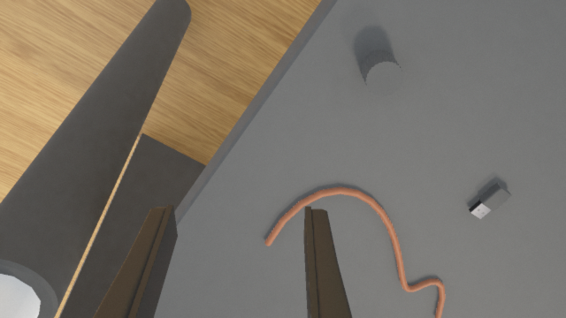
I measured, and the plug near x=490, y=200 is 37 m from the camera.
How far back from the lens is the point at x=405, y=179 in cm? 36.8cm
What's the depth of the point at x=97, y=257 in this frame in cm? 90cm
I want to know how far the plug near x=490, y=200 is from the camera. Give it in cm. It looks closer to 37cm, so I'd double-check that 37 m.
